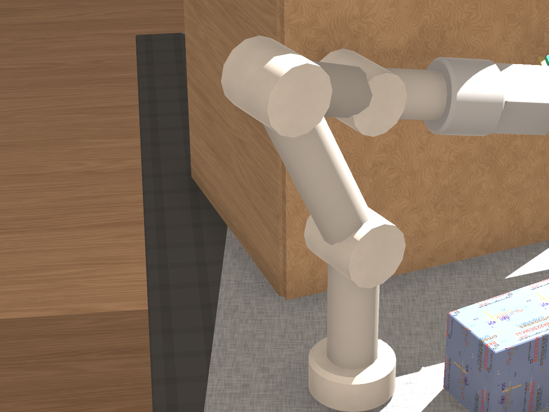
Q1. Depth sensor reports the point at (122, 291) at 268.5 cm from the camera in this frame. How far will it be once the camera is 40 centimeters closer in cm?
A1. 228.5 centimeters.

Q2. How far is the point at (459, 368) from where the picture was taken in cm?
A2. 115.7 centimeters.

